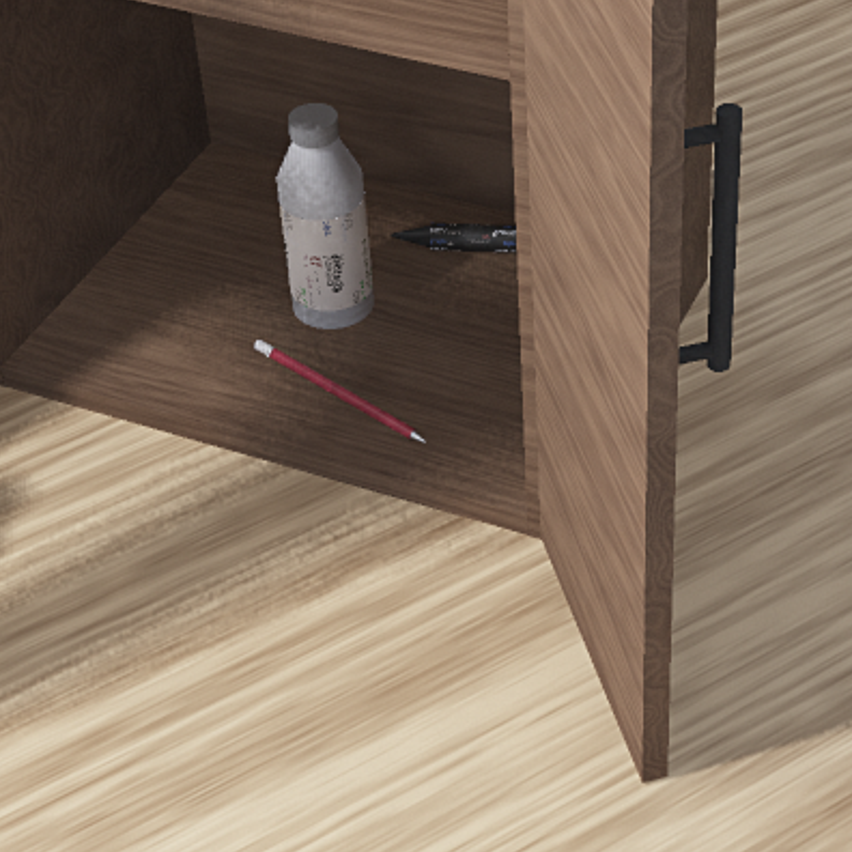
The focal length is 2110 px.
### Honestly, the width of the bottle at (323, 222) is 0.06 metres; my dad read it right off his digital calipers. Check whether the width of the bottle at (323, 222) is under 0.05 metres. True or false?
False

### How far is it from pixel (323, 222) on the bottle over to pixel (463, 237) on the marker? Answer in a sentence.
I get 0.16 metres.

